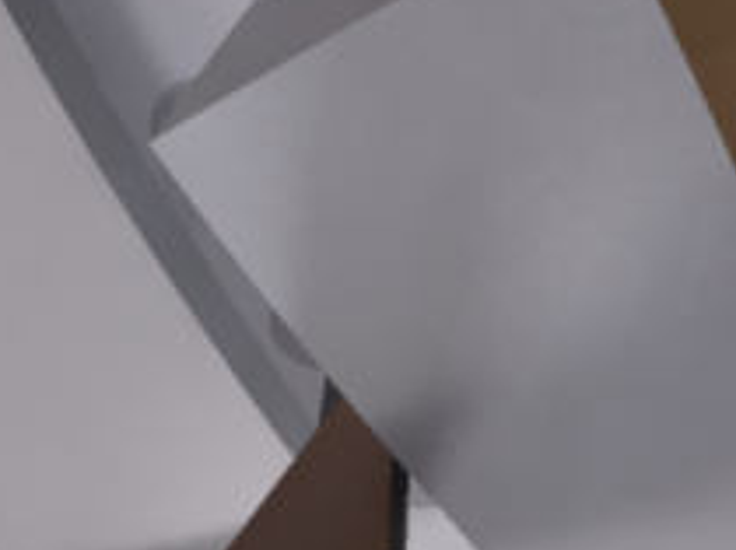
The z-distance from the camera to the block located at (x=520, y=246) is 0.07 m.
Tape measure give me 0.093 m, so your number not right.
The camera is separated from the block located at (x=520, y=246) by 0.093 m.
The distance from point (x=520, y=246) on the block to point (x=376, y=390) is 0.026 m.
